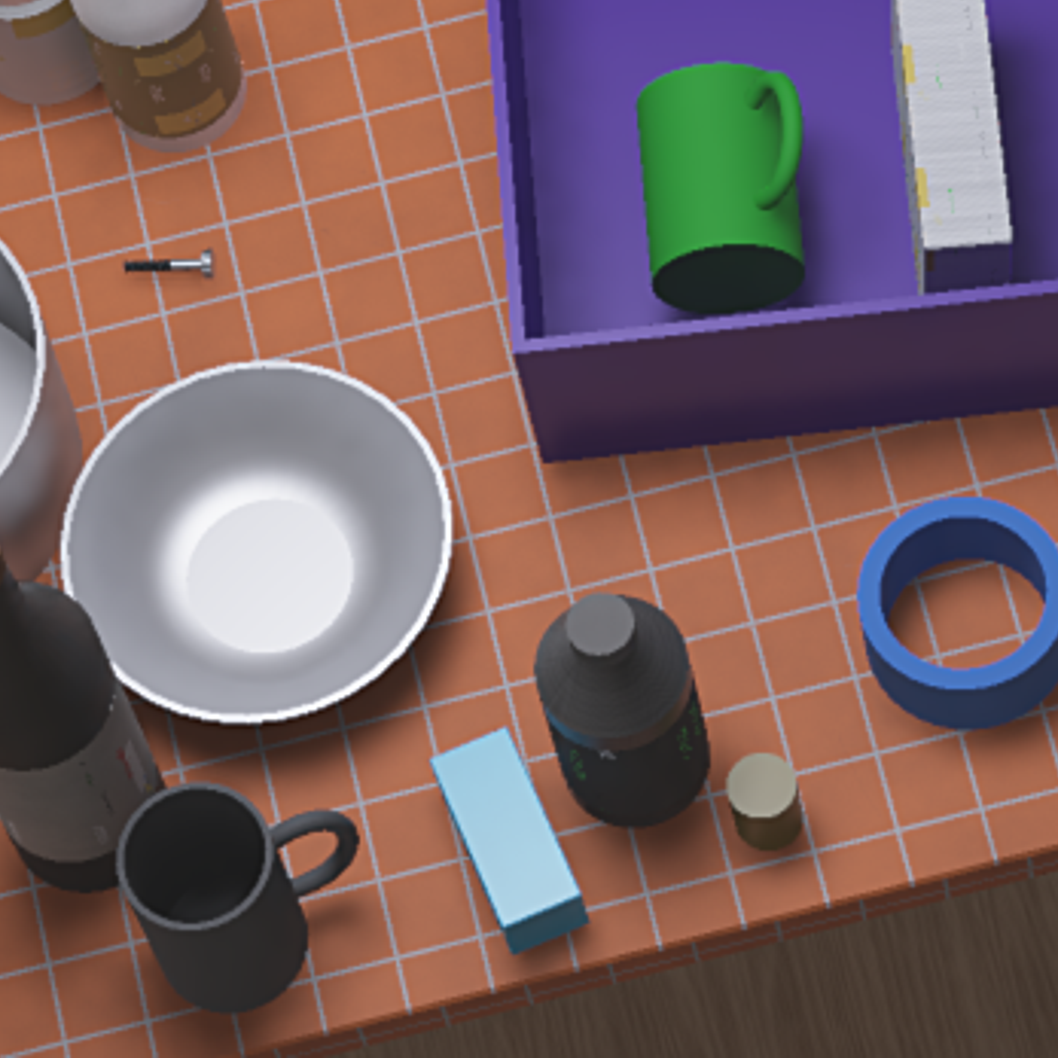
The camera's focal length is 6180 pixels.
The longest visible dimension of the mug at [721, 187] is 0.4 ft.
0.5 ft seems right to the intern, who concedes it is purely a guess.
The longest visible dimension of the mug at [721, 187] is 0.4 ft.
